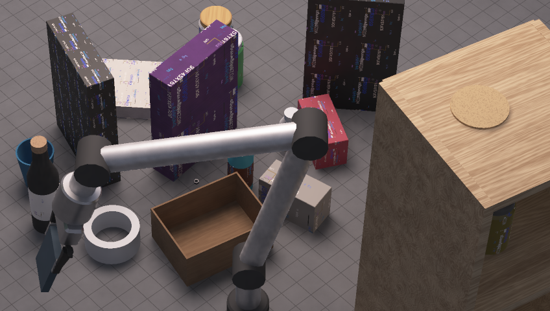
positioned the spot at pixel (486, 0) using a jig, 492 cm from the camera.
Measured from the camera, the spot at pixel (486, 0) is 492 cm away.
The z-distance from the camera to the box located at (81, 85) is 412 cm.
